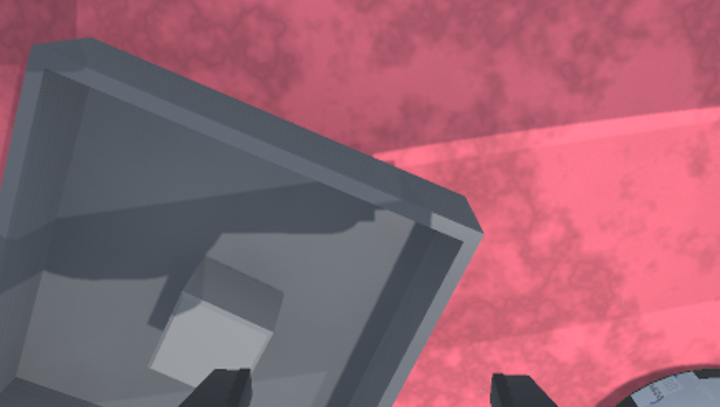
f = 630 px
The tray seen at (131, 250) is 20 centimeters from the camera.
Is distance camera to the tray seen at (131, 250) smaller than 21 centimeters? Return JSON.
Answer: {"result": true}
